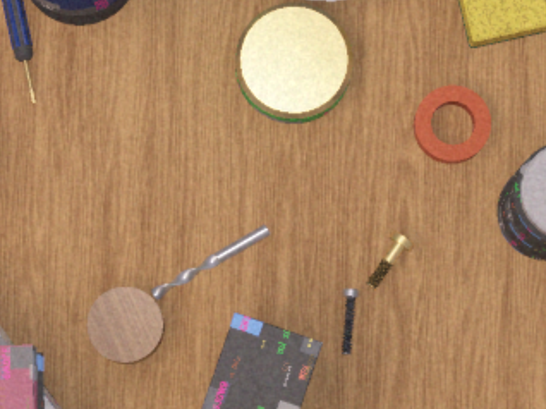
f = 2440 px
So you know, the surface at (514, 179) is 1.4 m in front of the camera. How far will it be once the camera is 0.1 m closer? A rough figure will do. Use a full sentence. Going by the figure you gave, it's 1.3 m.
